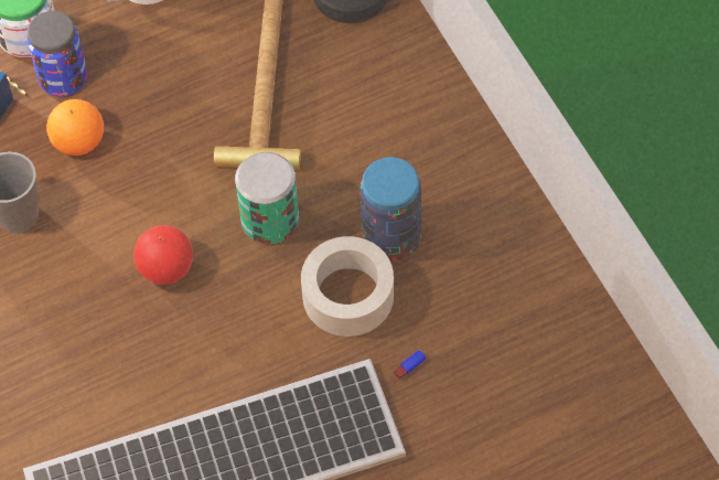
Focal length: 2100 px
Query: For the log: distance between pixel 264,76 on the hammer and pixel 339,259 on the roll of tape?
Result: 0.29 meters
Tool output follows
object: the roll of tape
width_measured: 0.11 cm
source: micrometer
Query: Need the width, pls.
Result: Roughly 0.11 meters. The 0.11 cm figure must have the wrong number or unit.
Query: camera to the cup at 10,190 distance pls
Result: 2.69 meters
